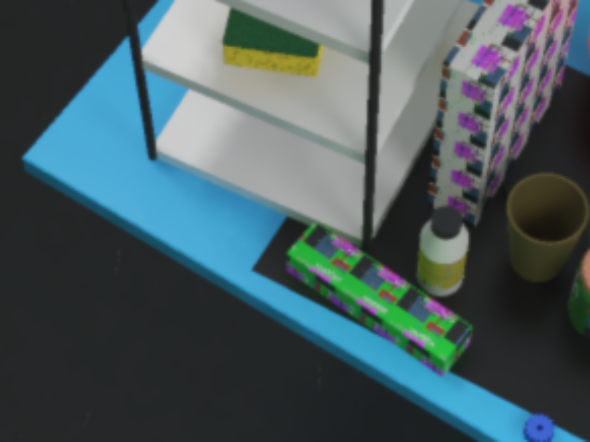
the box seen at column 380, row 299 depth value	1.72 m.
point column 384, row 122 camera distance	1.65 m.
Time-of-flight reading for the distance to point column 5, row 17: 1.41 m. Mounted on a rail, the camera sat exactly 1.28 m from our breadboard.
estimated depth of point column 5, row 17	1.41 m.
